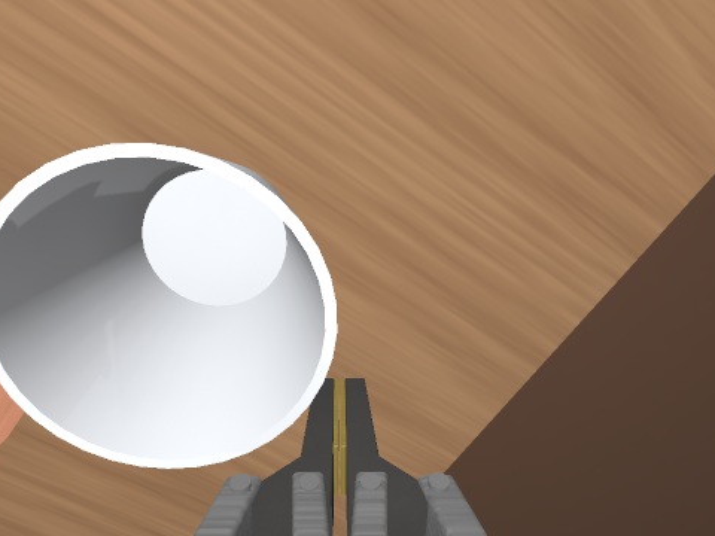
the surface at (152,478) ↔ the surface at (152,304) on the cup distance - 100 mm.
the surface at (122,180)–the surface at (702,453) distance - 1646 mm.
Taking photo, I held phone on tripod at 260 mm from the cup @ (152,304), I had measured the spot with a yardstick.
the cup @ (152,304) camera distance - 260 mm.
